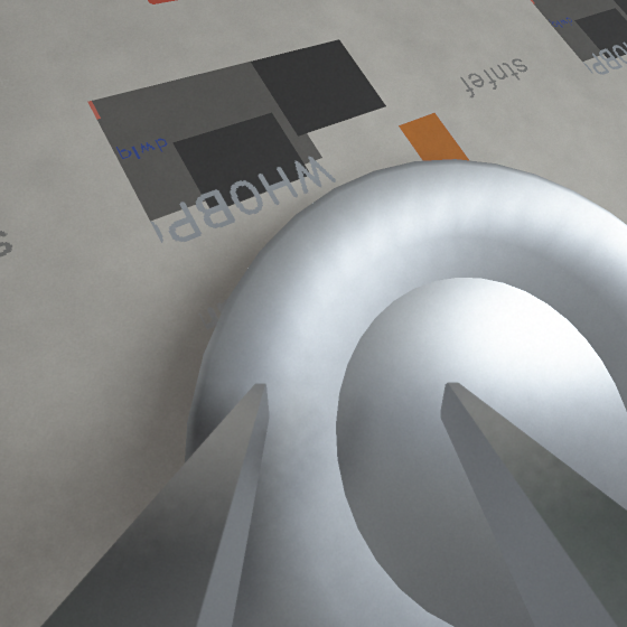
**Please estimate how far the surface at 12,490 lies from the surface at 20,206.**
Roughly 10.6 centimetres

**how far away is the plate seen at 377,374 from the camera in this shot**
Roughly 13.2 centimetres

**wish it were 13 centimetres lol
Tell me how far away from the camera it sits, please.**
Roughly 13.2 centimetres

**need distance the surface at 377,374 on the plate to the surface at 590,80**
Roughly 26.2 centimetres

